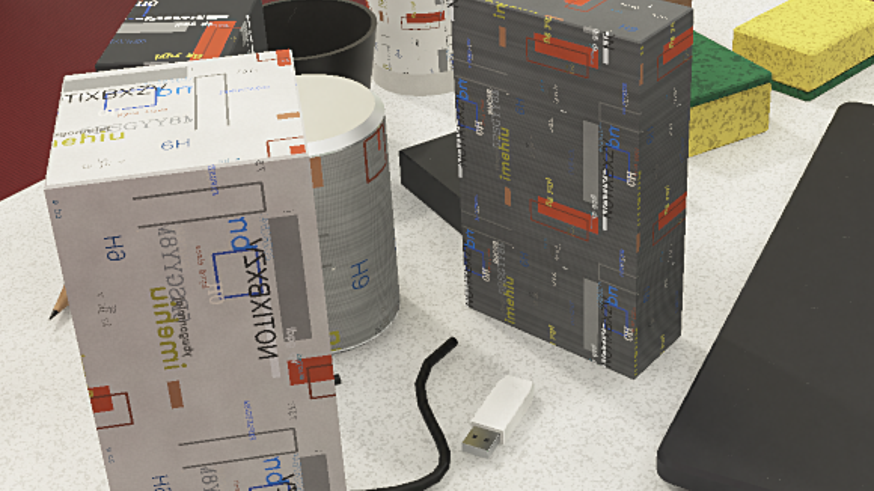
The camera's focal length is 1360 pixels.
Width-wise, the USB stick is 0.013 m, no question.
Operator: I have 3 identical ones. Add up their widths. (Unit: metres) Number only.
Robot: 0.039
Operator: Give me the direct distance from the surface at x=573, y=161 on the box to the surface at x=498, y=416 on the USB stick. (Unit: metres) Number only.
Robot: 0.083
